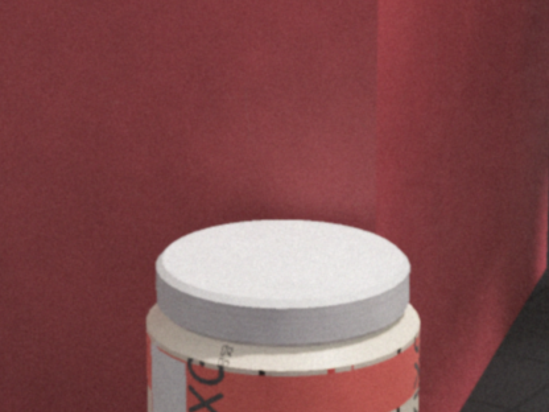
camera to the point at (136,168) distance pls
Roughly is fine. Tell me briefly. The camera sees the point at (136,168) at a depth of 0.76 meters.
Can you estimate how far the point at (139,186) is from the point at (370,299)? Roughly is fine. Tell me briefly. Measured in 3D, the distance from the point at (370,299) to the point at (139,186) is 0.11 meters.
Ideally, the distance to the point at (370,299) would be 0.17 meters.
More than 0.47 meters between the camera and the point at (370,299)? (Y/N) Y
